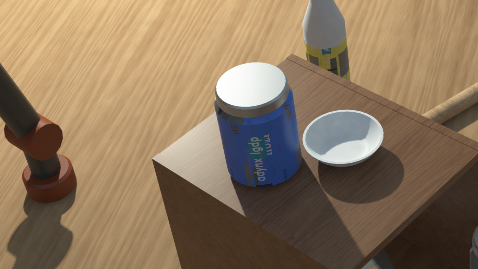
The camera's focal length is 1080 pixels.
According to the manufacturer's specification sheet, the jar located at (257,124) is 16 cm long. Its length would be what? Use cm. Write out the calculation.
True span = 16.0 cm, as given
So the length is 16.0 cm.
